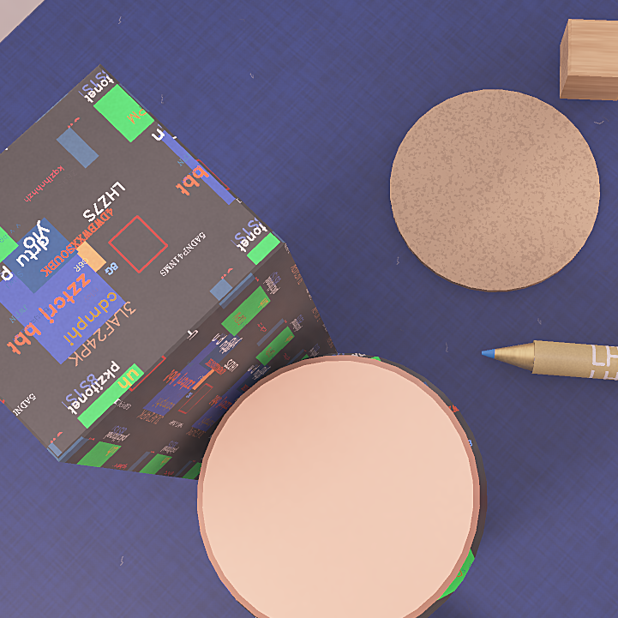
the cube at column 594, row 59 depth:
41.9 cm
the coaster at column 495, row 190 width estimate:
9.4 cm
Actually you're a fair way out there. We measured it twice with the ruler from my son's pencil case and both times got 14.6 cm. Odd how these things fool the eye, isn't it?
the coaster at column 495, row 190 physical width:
14.6 cm
